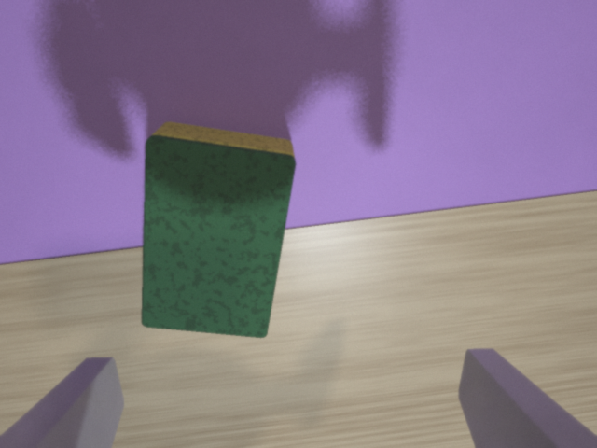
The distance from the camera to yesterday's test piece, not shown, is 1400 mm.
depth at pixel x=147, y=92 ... 181 mm
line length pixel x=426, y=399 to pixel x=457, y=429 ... 36 mm
